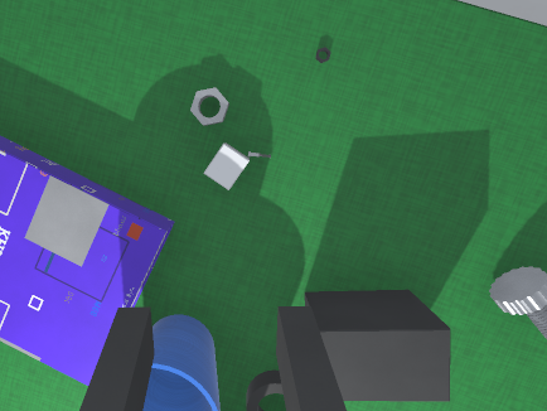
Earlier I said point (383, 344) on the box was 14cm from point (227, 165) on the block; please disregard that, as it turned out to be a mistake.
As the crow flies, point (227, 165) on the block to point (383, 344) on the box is 15.6cm.
